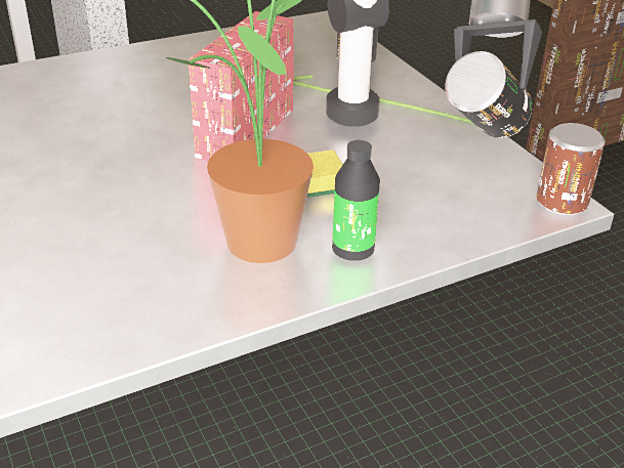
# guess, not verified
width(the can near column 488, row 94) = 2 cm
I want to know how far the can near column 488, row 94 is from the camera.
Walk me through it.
True span ~ 6.9 cm
Opposite edges: (467, 117), (510, 73)
Span in pixels = sqrt((510 - 467)**2 + (117 - 73)**2) = 62 px
Focal length ~ 840 px
Depth = focal length * true span / span in pixels = 840 * 6.9 / 62 = 93.5 cm
